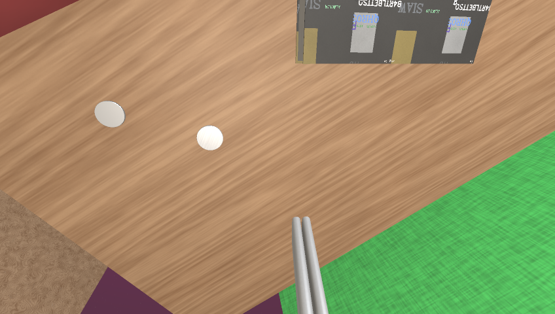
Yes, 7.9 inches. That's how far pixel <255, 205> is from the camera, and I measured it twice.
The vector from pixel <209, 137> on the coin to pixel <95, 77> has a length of 3 inches.
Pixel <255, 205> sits 7.9 inches from the camera.
